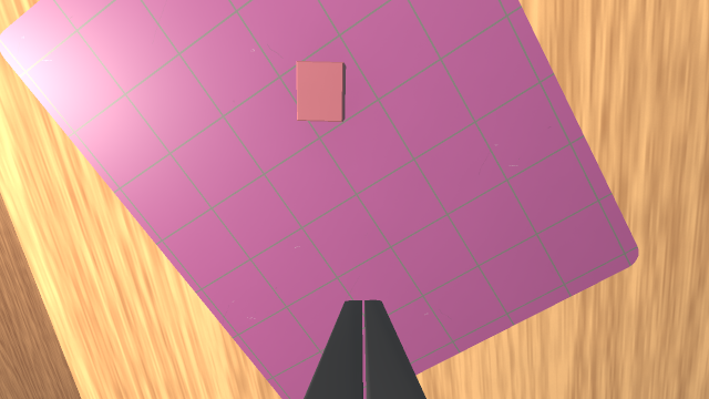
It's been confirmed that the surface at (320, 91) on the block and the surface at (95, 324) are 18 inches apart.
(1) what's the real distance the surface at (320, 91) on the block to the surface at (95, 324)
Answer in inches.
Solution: 18 inches
